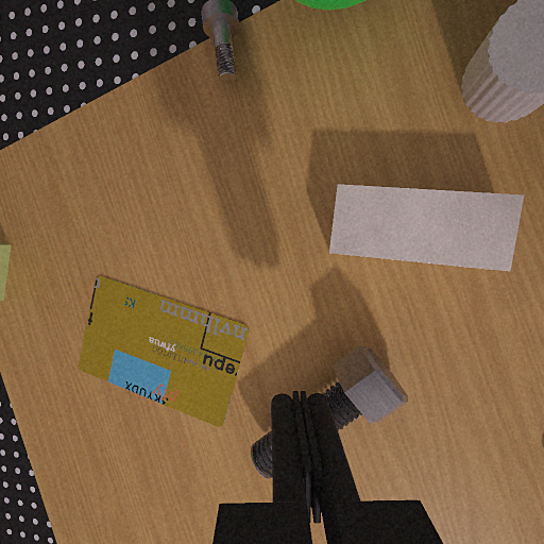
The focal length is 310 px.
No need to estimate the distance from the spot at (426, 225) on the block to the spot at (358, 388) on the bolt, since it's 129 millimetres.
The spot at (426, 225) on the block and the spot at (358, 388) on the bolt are 129 millimetres apart.
